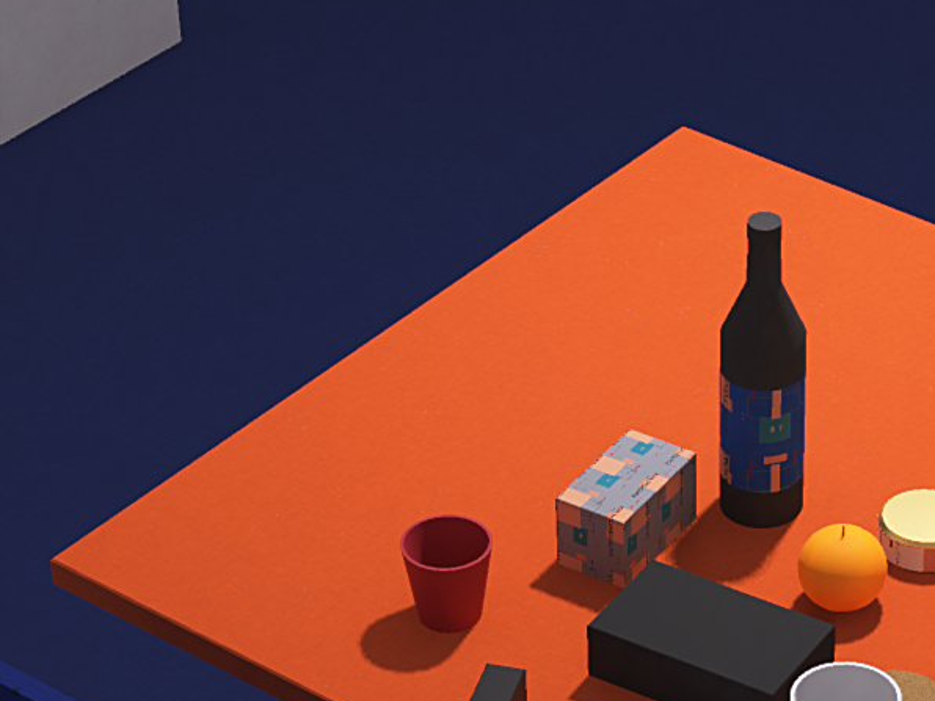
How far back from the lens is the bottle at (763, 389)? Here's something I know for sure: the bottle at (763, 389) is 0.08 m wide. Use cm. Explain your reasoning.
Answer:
Physical span ≈ 8.0 cm (given)
Endpoints: (720, 370), (805, 370)
Span in the image = 805 - 720 = 85 px
Focal length ≈ 3670 px
Depth = focal length × physical span / span in the image = 3670 × 8.0 / 85 = 345.4 cm
